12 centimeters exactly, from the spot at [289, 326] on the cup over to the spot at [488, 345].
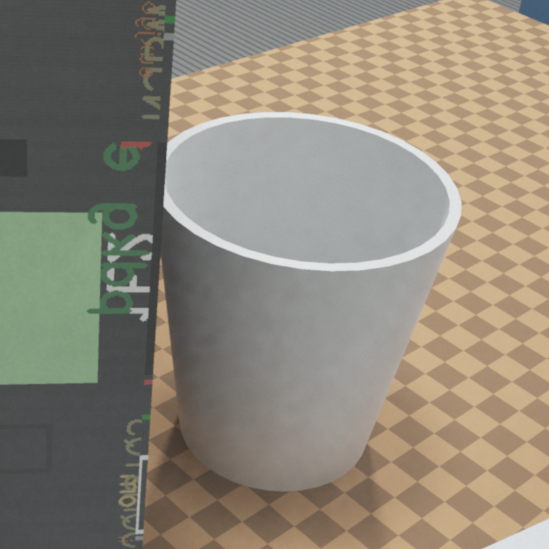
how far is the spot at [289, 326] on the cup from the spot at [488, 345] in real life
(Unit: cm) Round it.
12 centimeters
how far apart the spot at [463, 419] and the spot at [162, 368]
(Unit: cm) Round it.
9 centimeters
